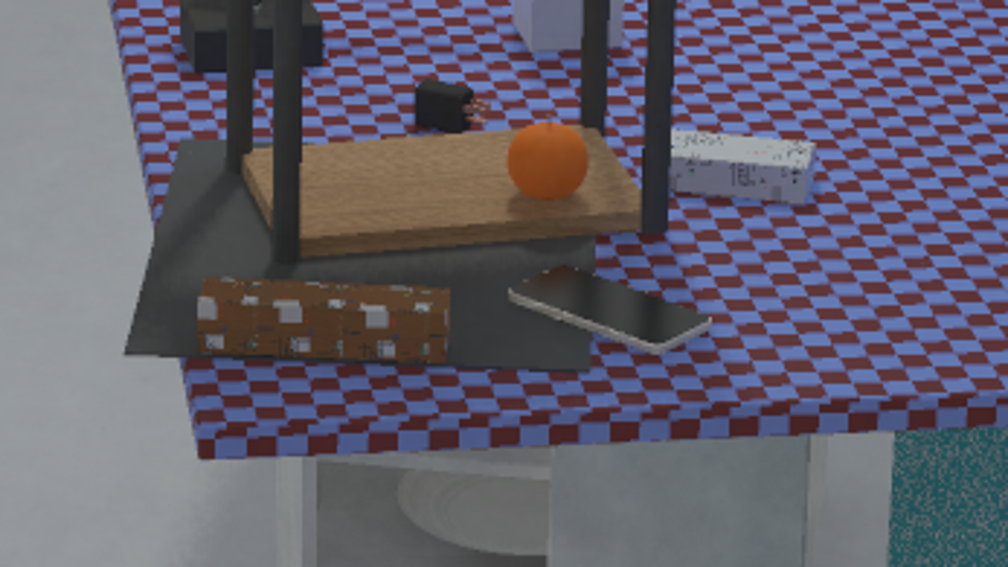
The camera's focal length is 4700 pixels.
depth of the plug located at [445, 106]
Roughly 3.84 m.
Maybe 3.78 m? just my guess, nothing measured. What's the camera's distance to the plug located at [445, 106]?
Roughly 3.84 m.
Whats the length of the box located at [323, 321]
Roughly 0.18 m.
